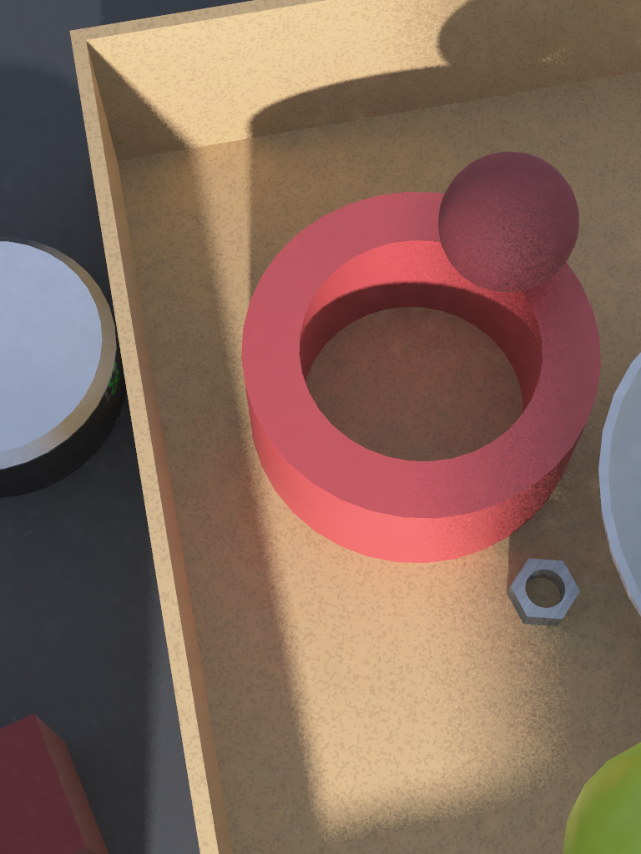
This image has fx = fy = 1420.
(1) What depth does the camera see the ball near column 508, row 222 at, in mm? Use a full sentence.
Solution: The depth of the ball near column 508, row 222 is 415 mm.
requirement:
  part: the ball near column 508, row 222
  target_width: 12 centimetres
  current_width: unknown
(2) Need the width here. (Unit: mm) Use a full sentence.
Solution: Edge to edge, the ball near column 508, row 222 spans 42 mm.
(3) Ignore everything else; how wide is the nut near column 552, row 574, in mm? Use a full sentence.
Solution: The nut near column 552, row 574 has a width of 19 mm.
